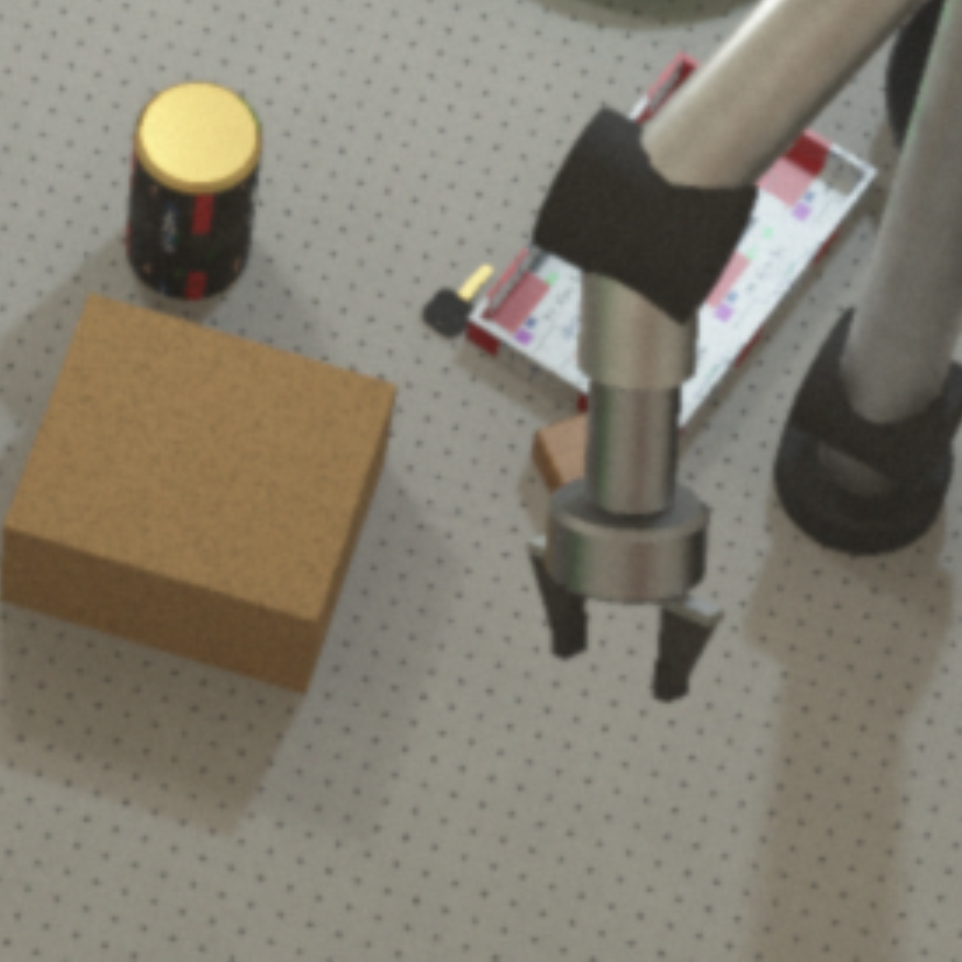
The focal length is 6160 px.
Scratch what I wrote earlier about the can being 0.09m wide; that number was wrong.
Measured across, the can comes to 0.06m.
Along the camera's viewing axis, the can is 3.12m out.
